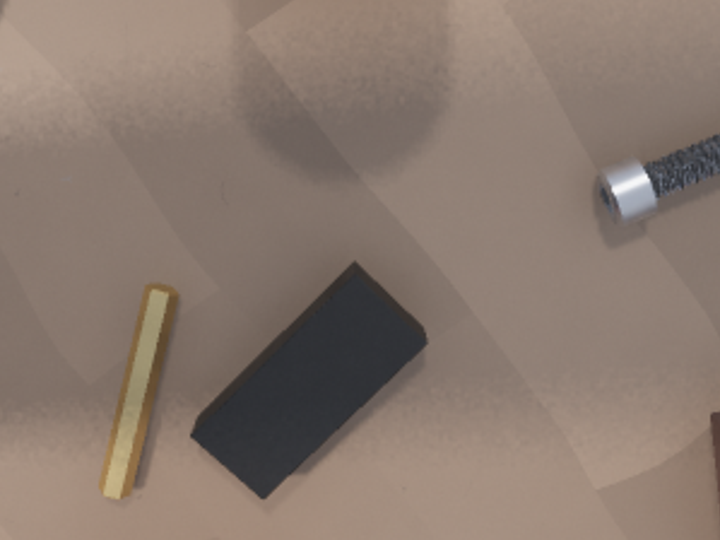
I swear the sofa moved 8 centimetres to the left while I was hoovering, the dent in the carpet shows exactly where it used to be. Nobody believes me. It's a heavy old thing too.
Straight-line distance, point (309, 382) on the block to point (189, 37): 9.1 centimetres.
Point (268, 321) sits 27.7 centimetres from the camera.
